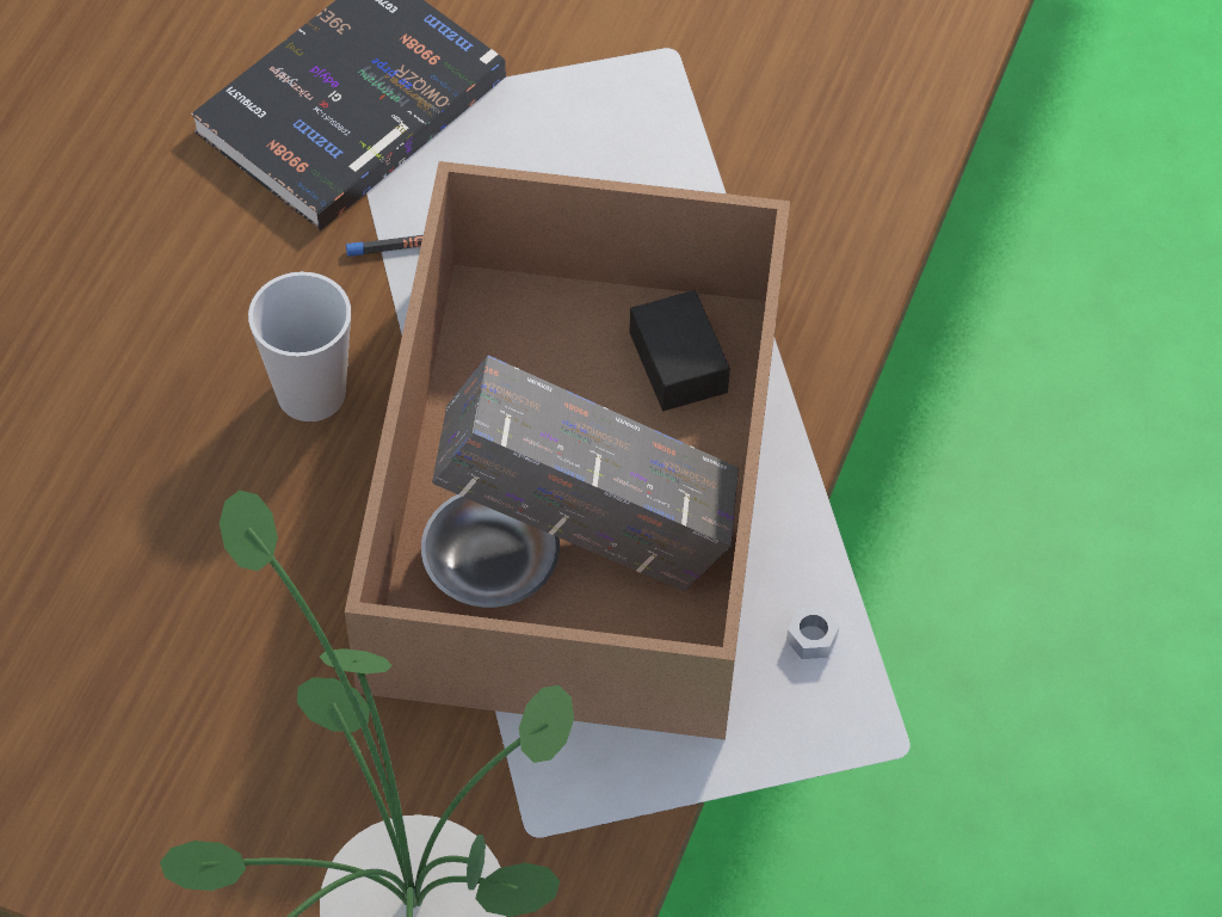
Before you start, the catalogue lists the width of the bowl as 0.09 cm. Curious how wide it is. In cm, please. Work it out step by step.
0.09 cm can't be right, so I'll go by the picture.
Distance: about 192.3 cm
Edge pixels: (424, 533), (543, 584)
Apparent span = sqrt((543 - 424)^2 + (584 - 533)^2) = 129 px
Focal length: about 2690 px
Actual span = distance * apparent span / focal length = 192.3 * 129 / 2690 = 9.2 cm
